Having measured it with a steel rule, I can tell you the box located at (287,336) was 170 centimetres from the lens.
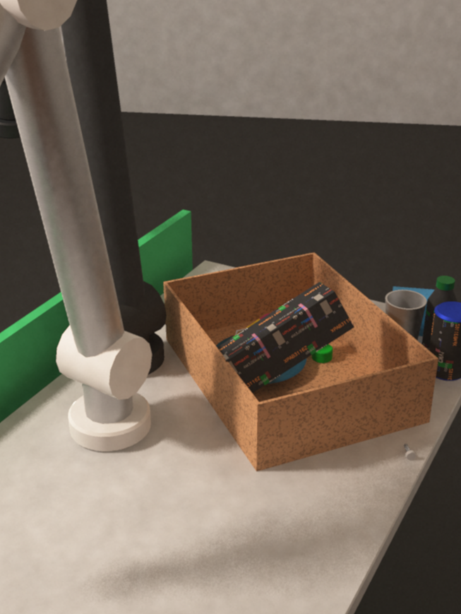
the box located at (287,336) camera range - 170 centimetres
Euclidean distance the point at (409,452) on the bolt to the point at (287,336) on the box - 32 centimetres
